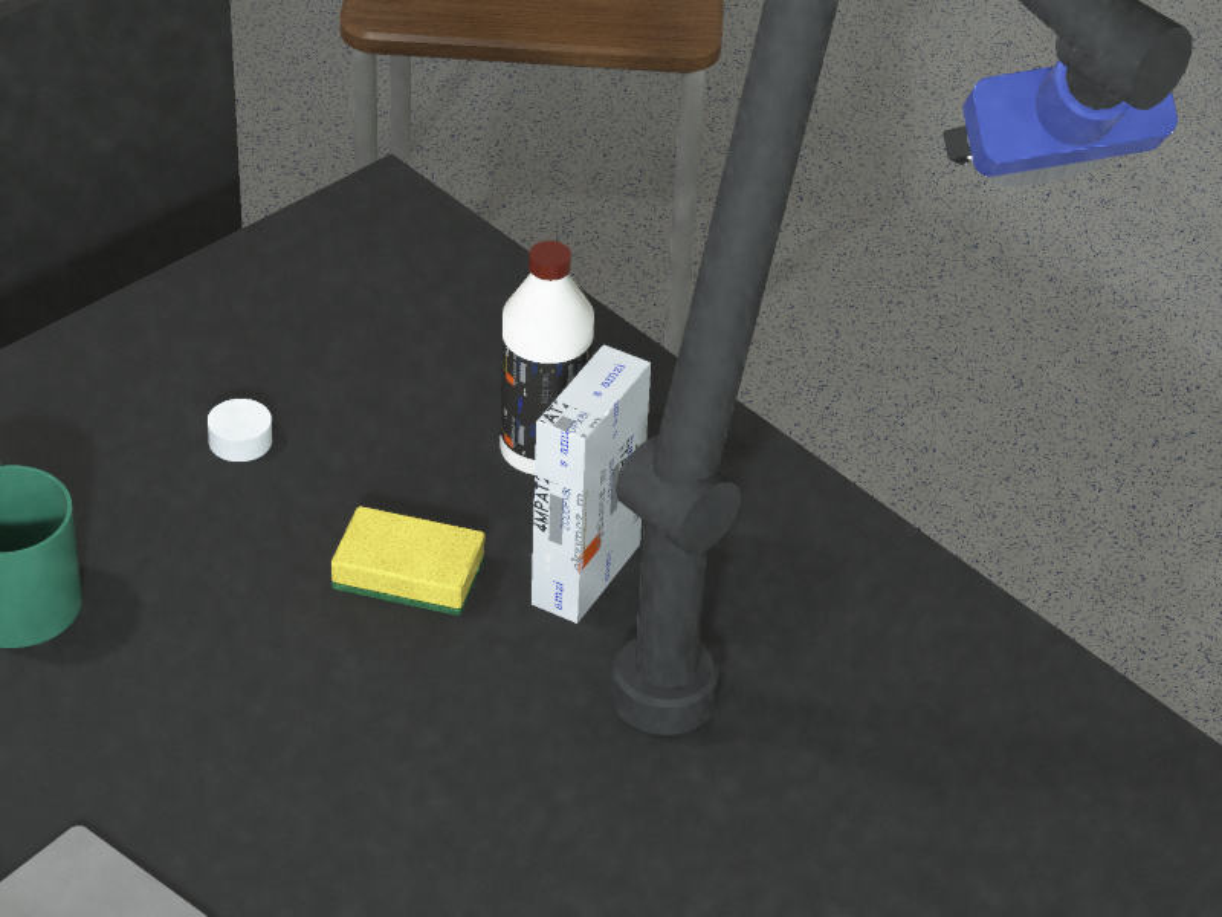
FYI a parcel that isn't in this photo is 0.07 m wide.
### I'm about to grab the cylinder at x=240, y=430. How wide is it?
Approximately 0.05 m

